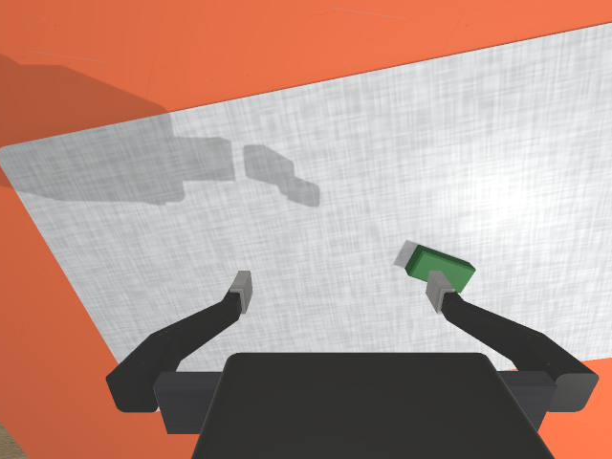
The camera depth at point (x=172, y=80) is 18.6 cm.
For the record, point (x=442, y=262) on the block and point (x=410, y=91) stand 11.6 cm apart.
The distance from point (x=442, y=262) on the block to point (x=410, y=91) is 11.6 cm.
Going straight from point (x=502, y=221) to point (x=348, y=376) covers 19.4 cm.
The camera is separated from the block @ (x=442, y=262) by 20.6 cm.
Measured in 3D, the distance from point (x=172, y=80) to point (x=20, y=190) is 13.8 cm.
